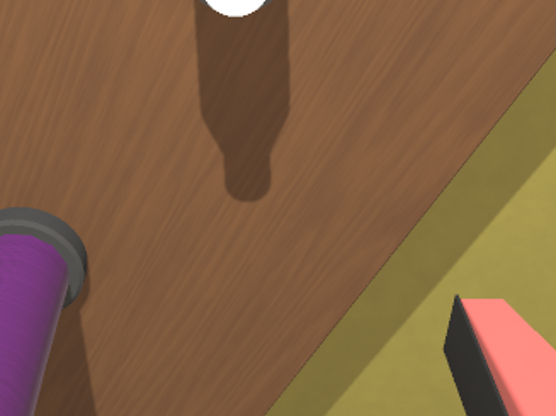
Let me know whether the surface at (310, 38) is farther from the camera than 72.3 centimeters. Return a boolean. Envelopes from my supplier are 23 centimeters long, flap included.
False

